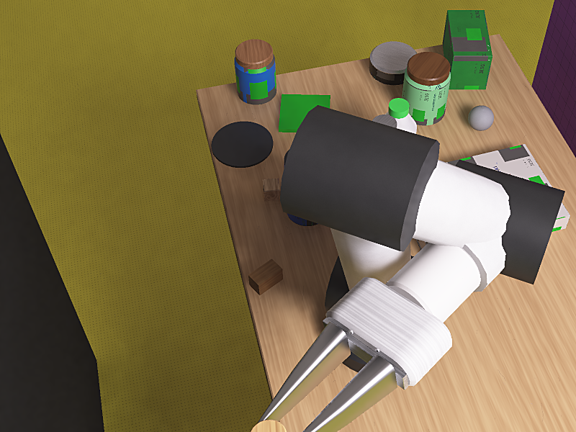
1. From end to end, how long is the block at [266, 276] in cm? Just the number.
4.8
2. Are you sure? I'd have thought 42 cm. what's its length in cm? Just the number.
4.8
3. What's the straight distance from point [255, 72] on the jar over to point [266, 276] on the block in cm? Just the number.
37.7
